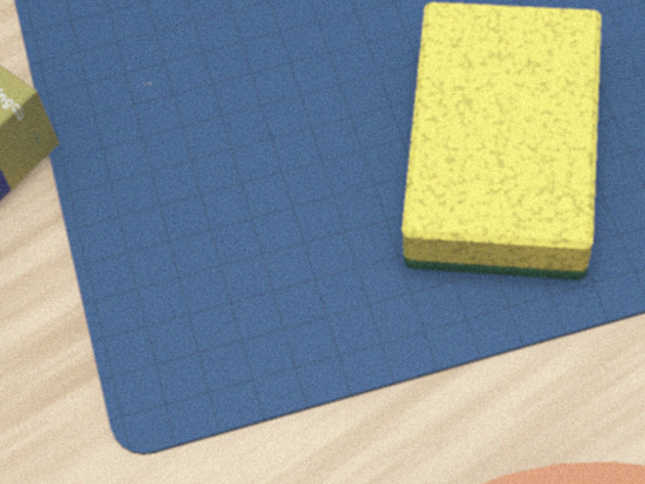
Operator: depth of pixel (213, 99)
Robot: 0.554 metres
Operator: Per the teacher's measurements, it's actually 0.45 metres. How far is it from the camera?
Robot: 0.45 metres
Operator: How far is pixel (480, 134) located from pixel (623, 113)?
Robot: 0.052 metres
